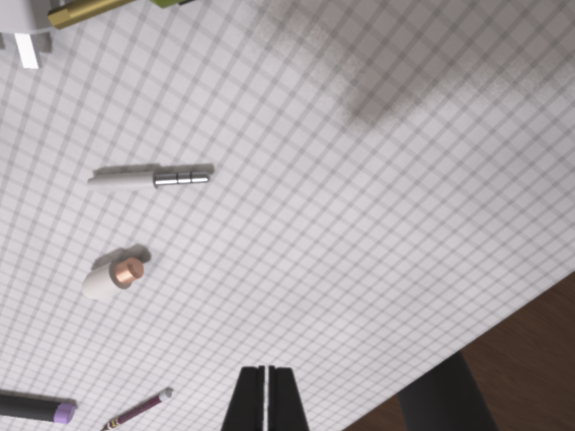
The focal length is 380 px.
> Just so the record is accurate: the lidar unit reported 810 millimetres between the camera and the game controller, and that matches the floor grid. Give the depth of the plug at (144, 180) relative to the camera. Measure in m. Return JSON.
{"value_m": 0.201}
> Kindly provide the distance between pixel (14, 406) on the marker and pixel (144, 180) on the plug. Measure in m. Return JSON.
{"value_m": 0.259}
